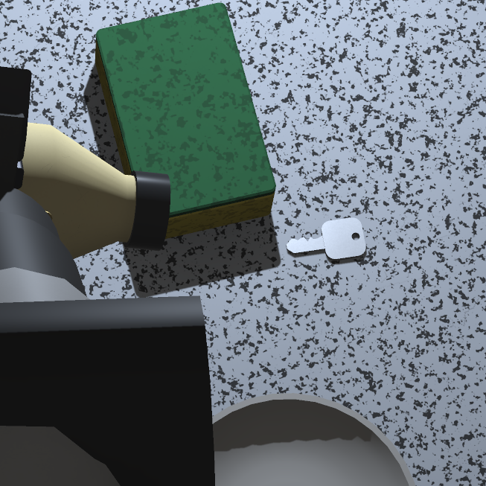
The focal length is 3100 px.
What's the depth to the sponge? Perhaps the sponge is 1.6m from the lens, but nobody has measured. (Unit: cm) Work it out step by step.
Real span ≈ 10.8 cm
Opposite edges: (157, 16), (212, 227)
Apparent span = √((212 - 157)² + (227 - 16)²) = 218 px
Depth = focal length × real span / apparent span = 3100 × 10.8 / 218 = 153.6 cm
